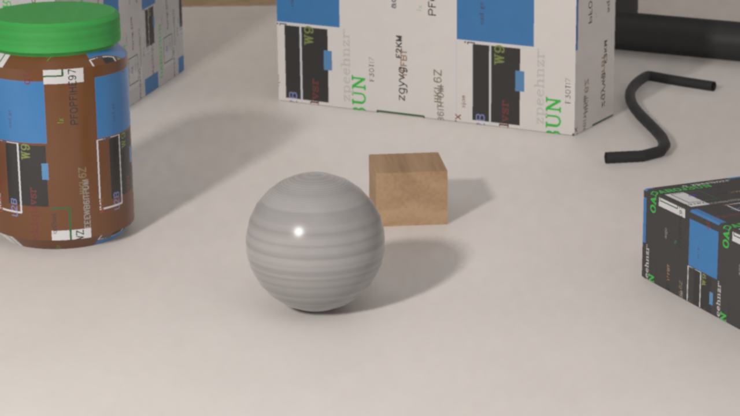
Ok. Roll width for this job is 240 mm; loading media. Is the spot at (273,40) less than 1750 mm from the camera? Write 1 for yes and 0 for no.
1

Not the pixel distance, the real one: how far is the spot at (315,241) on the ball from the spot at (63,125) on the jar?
Approximately 162 mm.

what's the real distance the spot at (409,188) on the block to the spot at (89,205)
Approximately 149 mm.

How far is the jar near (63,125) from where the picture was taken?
Approximately 951 mm.

